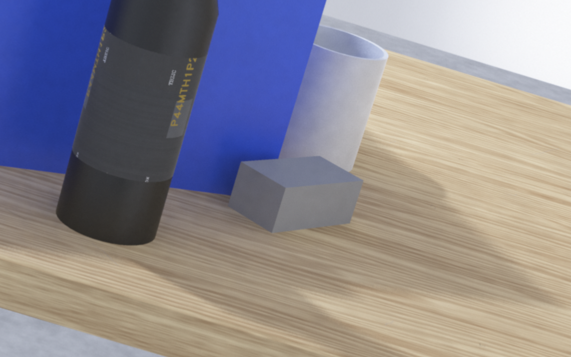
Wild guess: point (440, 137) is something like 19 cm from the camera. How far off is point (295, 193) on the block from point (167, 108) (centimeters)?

14.1 cm

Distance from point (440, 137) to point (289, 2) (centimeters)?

35.1 cm

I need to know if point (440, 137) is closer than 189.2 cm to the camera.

yes

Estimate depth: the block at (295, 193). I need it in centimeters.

103.7 cm

